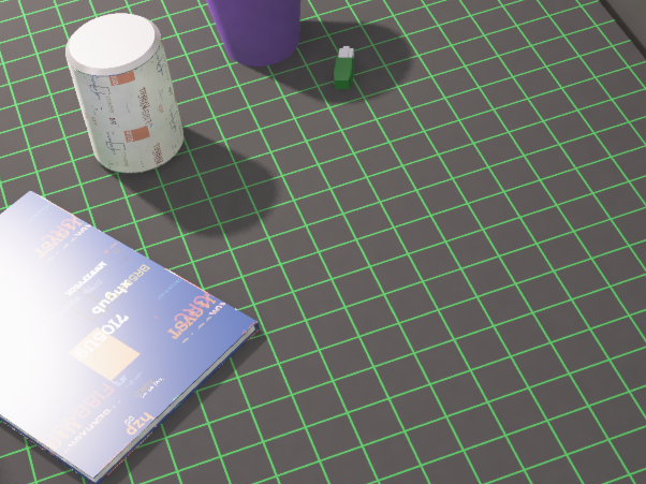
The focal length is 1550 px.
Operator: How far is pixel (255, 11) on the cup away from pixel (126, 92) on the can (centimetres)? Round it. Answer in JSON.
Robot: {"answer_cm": 15}
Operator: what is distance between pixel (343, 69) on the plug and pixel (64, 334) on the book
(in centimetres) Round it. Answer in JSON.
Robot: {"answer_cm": 34}
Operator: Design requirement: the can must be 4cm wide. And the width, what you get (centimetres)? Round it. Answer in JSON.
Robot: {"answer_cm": 7}
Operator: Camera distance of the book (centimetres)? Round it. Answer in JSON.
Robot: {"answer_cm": 111}
